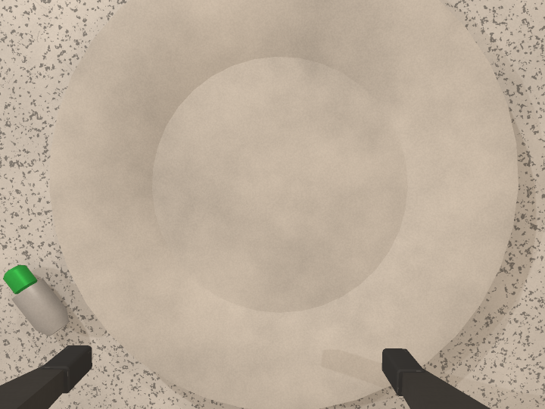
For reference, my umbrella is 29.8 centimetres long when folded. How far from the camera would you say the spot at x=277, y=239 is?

19.9 centimetres.

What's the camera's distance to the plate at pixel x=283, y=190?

19.7 centimetres from the camera.

